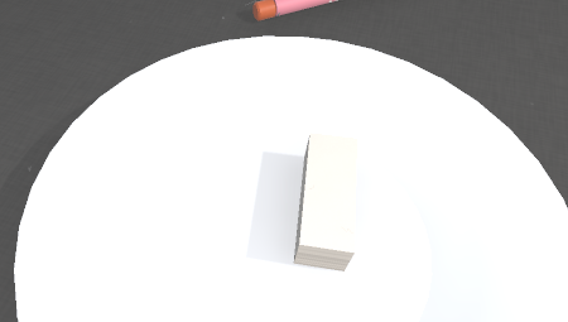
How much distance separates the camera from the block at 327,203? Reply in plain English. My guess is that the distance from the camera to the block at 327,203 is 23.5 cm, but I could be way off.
Estimated at 17 cm.
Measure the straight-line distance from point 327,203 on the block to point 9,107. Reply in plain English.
Just about 16.9 cm.
